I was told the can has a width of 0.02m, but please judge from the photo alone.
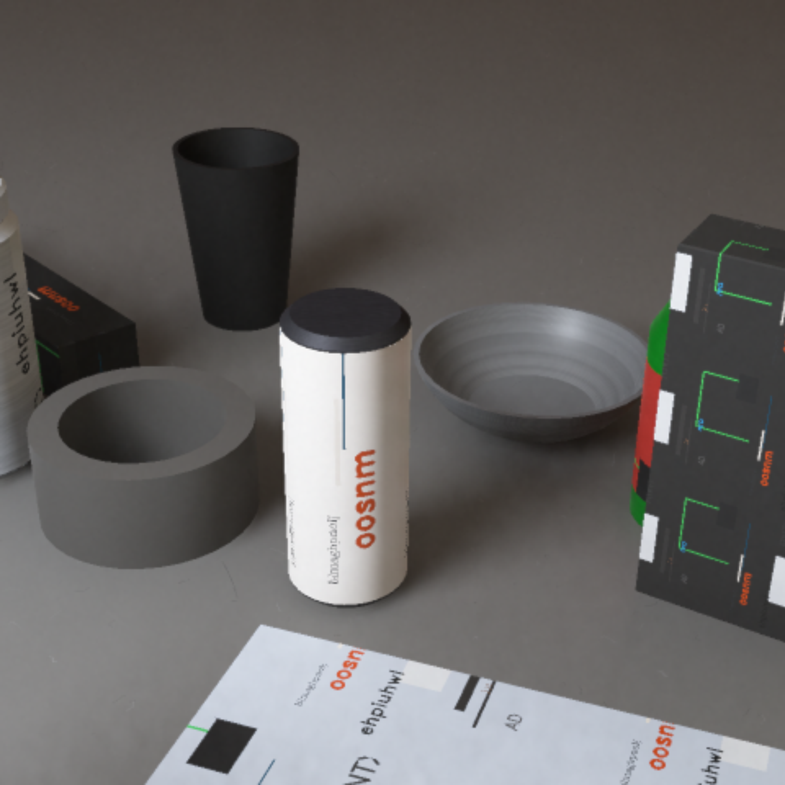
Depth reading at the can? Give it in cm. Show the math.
Real span ≈ 5.1 cm
Edge pixels: (285, 448), (408, 448)
Span in pixels = 408 - 285 = 123 px
Focal length ≈ 1340 px
Distance = focal length * real span / span in pixels = 1340 * 5.1 / 123 = 55.6 cm
